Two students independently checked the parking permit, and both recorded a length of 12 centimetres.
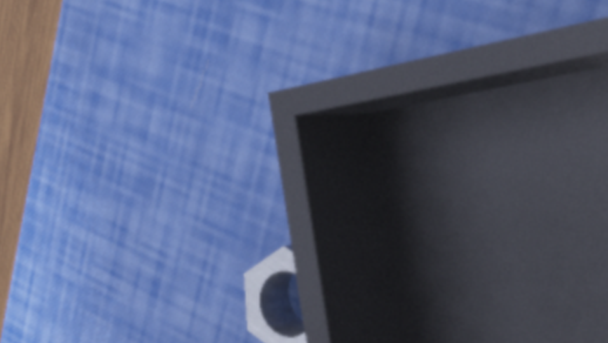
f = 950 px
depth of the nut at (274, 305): 15.7 centimetres
